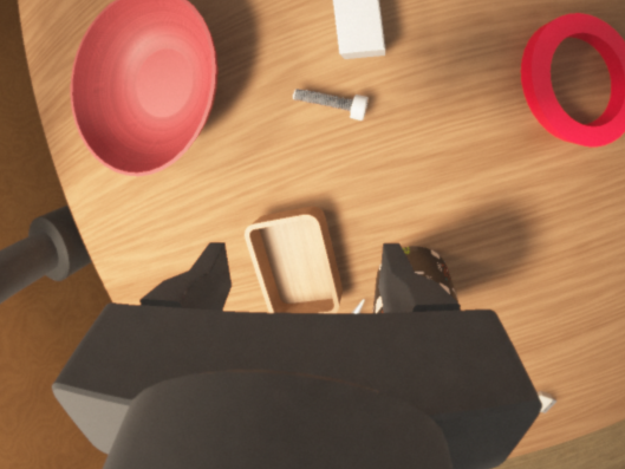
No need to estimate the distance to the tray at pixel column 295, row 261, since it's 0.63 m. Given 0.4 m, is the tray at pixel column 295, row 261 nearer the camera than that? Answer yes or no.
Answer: no
